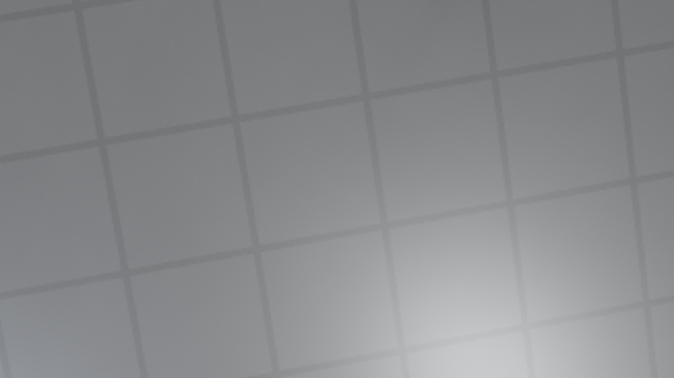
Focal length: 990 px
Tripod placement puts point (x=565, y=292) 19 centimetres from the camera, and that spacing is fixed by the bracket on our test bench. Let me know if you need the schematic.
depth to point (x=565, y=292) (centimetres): 19
